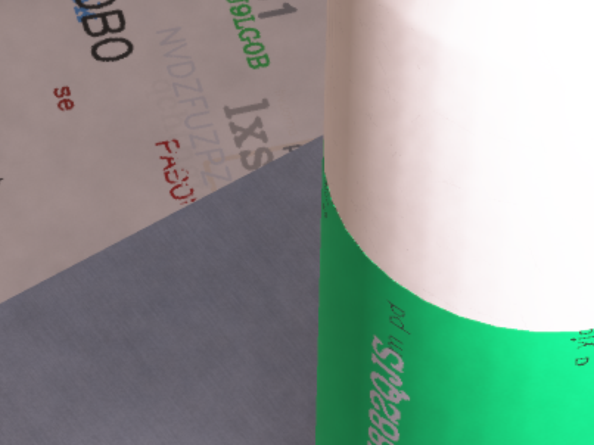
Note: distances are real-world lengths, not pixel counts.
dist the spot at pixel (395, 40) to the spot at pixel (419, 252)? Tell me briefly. 56 mm or so.
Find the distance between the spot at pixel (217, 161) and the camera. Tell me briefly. It's about 1550 mm away.
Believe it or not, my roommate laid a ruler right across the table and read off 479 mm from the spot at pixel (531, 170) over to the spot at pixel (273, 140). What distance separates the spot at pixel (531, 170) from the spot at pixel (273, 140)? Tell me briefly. No need to estimate: it's 479 mm.
